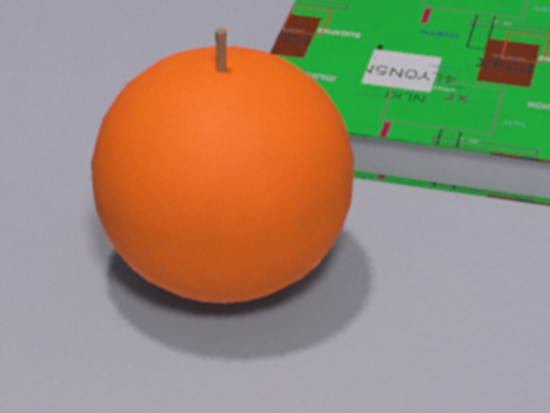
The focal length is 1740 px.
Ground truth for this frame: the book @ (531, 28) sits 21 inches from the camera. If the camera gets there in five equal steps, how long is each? 4.2 inches
